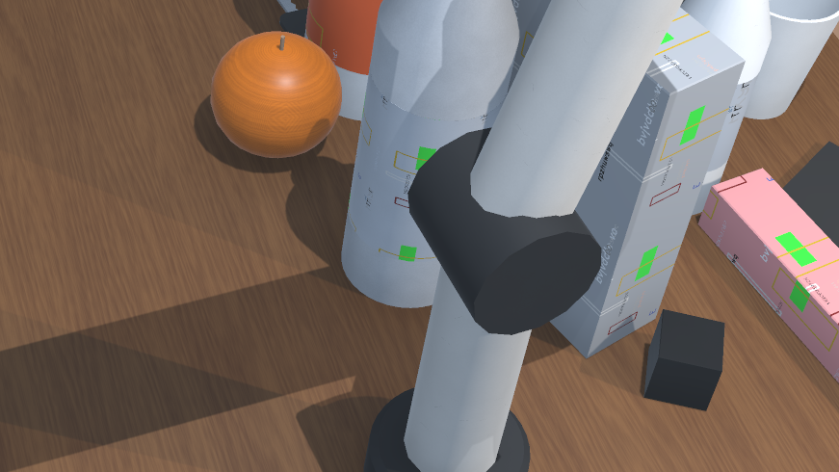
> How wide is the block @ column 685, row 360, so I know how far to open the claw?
4.2 centimeters
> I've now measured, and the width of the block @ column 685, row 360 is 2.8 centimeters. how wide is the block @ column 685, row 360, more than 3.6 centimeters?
no
